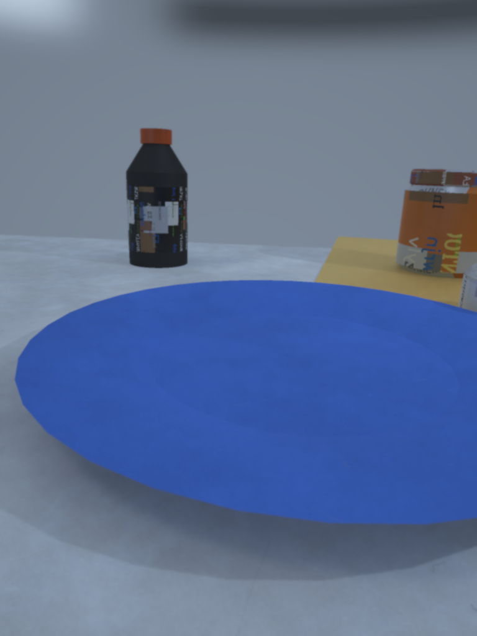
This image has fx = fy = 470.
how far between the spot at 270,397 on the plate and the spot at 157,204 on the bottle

Somewhere around 297 mm.

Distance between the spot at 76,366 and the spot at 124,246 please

About 403 mm apart.

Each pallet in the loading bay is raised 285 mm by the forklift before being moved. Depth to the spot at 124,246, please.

Its depth is about 575 mm.

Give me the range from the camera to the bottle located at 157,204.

Close to 436 mm.

